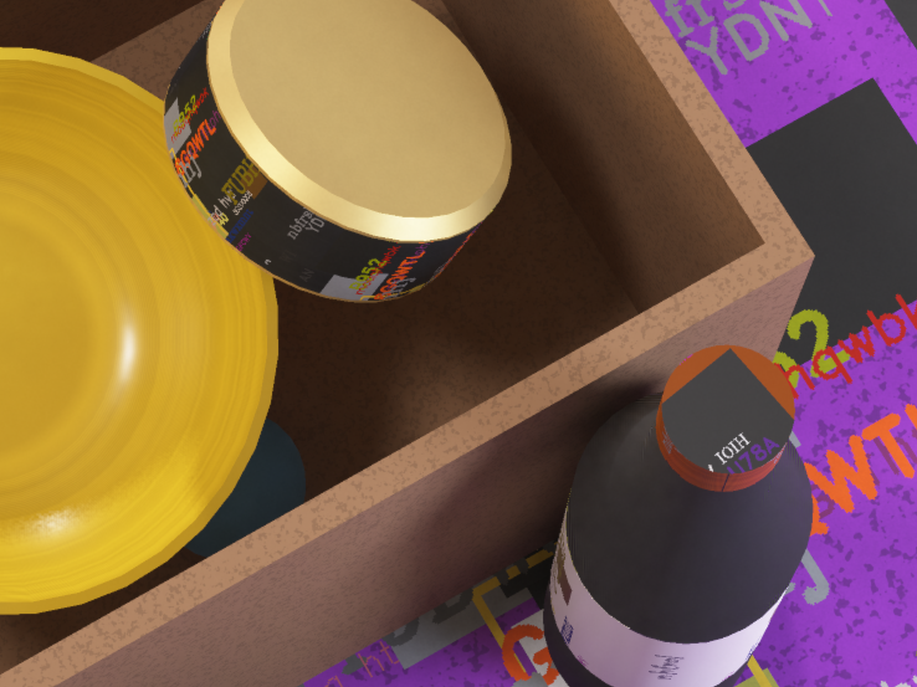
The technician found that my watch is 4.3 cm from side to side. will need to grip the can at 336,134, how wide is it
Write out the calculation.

Distance from the camera ≈ 95.6 cm
Edge pixels: (205, 28), (466, 241)
Span in pixels = √((466 − 205)² + (241 − 28)²) = 337 px
Focal length ≈ 3860 px
Actual span = distance from the camera × span in pixels ÷ focal length = 95.6 × 337 ÷ 3860 = 8.3 cm
